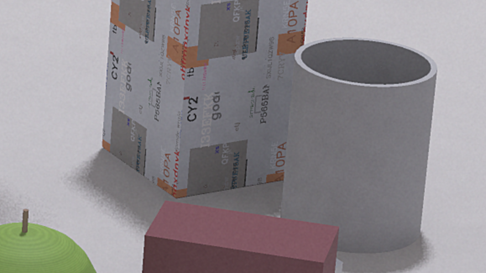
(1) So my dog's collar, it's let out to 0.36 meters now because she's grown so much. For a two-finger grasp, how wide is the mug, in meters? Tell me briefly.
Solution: The width across the mug works out to 0.07 meters.
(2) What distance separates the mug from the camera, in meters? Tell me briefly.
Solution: The z-distance from the camera to the mug is 1.36 meters.
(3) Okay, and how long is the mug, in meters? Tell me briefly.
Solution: The true length of the mug, not its pixel size, is 0.11 meters.
